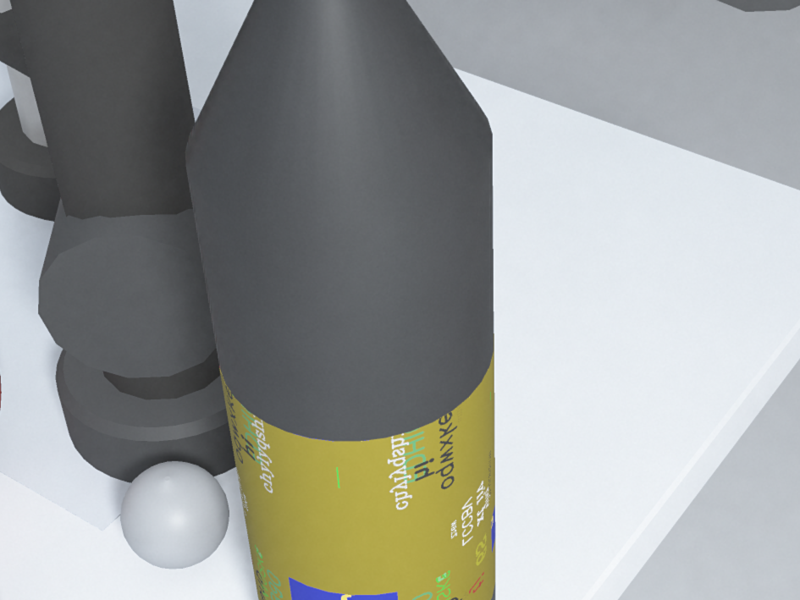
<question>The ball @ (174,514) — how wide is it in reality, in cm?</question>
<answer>Around 4.2 cm.</answer>
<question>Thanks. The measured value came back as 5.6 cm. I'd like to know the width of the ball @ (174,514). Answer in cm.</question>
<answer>5.6 cm.</answer>
